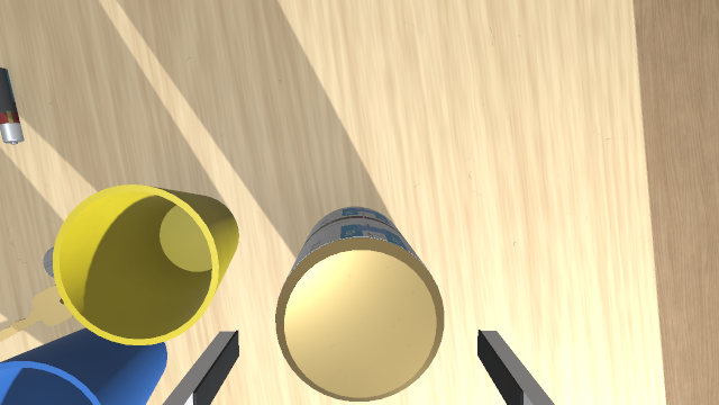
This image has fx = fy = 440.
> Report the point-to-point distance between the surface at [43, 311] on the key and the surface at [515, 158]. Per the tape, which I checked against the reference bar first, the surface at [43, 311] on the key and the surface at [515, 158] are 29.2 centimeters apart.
29.2 centimeters.
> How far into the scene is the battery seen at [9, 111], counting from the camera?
24.2 centimeters.
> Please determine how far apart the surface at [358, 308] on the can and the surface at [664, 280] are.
95.1 centimeters.
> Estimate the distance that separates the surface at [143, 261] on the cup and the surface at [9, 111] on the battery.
11.2 centimeters.
